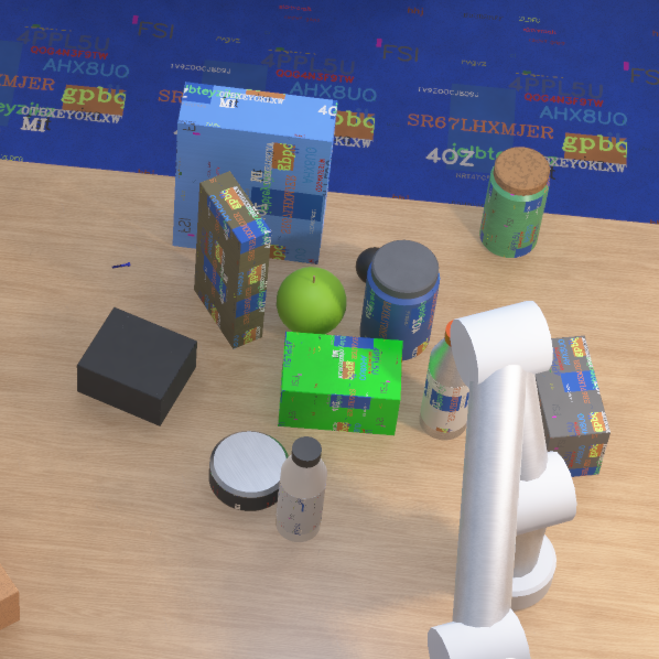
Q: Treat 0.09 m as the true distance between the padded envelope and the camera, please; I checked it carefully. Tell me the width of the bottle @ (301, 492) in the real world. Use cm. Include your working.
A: Distance ≈ 278.3 cm
Edges: (279, 486), (325, 492)
Apparent size = √((325 - 279)² + (492 - 486)²) = 46 px
Focal length ≈ 2720 px
True size = distance × apparent size / focal length = 278.3 × 46 / 2720 = 4.7 cm
